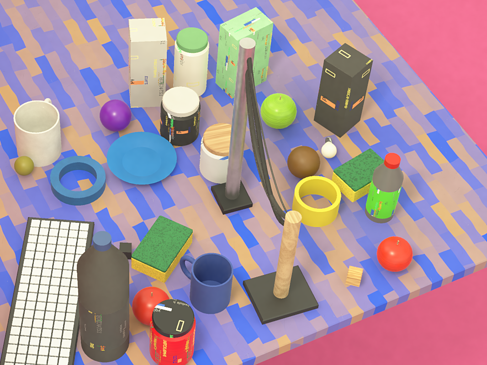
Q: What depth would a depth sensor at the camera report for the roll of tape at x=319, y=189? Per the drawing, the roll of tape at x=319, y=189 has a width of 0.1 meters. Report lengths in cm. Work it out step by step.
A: True size = 10.0 cm (from the question)
Edge pixels: (294, 197), (339, 205)
Apparent size = √((339 − 294)² + (205 − 197)²) = 46 px
Focal length ≈ 1200 px
Distance = focal length × true size / apparent size = 1200 × 10.0 / 46 = 260.9 cm
